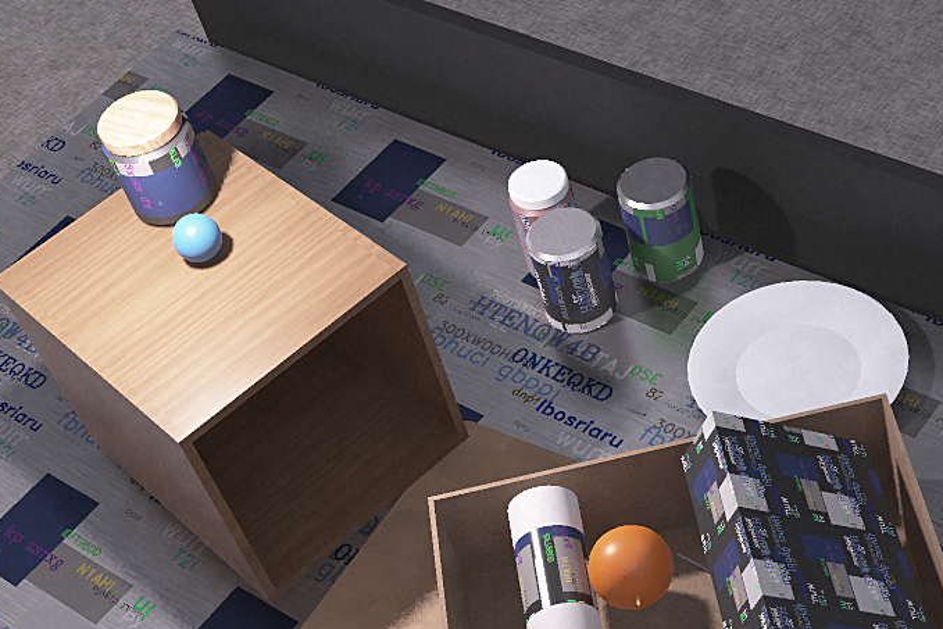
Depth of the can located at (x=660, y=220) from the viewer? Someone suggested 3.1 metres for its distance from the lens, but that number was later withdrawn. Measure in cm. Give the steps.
Real size ≈ 12.4 cm
Edge pixels: (649, 158), (670, 280)
Size in the image = √((670 − 649)² + (280 − 158)²) = 124 px
Focal length ≈ 1690 px
Depth = focal length × real size / size in the image = 1690 × 12.4 / 124 = 169.0 cm
